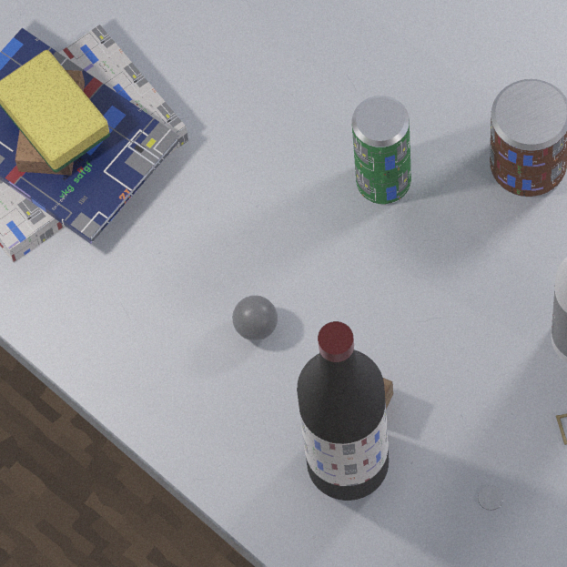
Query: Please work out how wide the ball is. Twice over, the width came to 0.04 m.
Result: 0.04 m
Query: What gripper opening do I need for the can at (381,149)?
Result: Roughly 0.05 m
